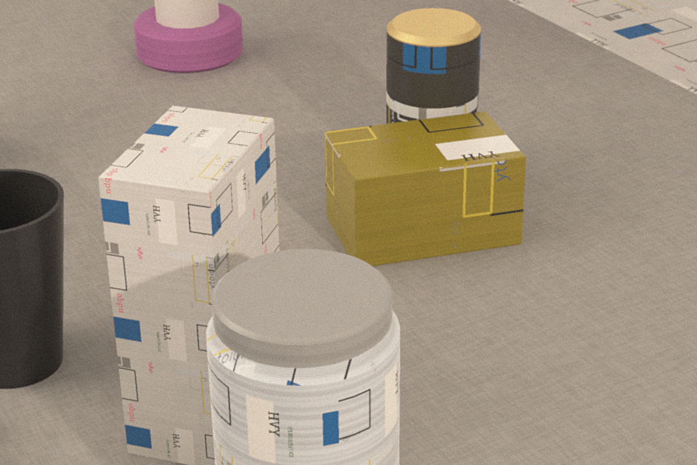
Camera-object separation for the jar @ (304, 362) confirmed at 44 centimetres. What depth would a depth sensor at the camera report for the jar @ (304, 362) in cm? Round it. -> 44 centimetres.
